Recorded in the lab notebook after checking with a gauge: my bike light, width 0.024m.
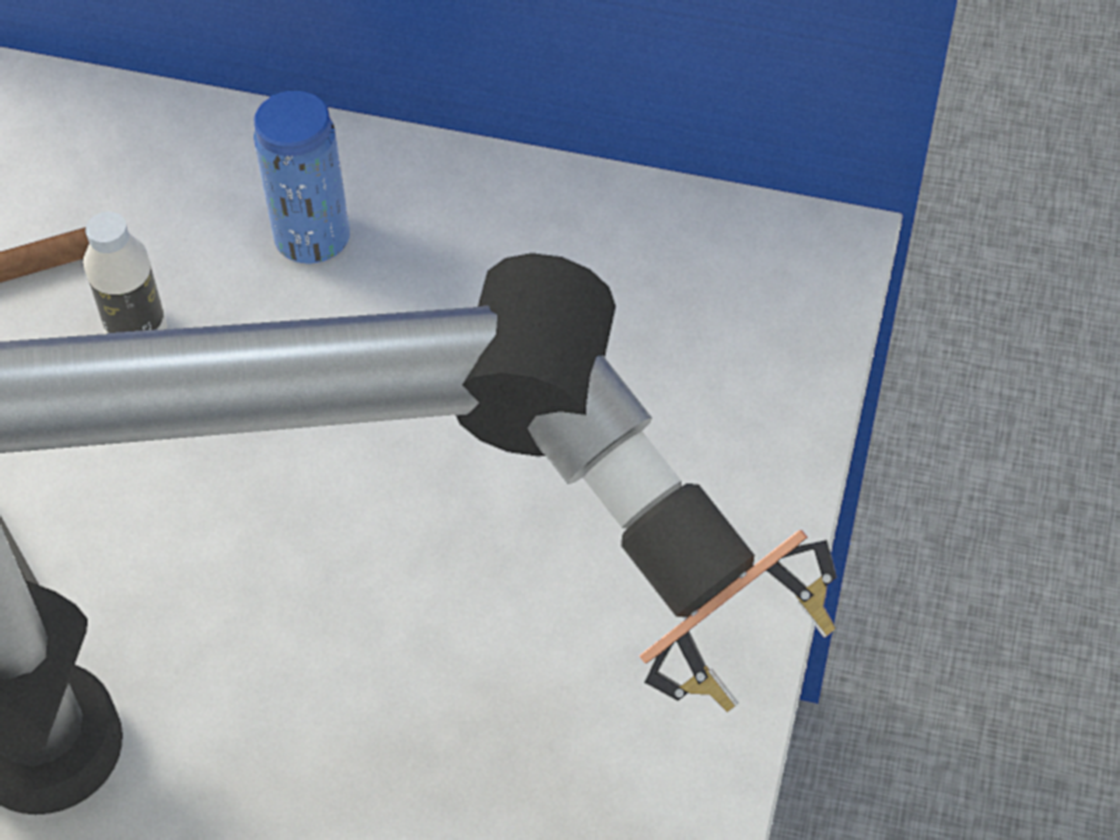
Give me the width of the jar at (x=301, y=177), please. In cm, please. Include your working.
Distance ≈ 158.7 cm
Endpoints: (264, 184), (340, 169)
Apparent size = sqrt((340 - 264)^2 + (184 - 169)^2) = 77 px
Focal length ≈ 2040 px
Physical size = distance * apparent size / focal length = 158.7 * 77 / 2040 = 6.0 cm
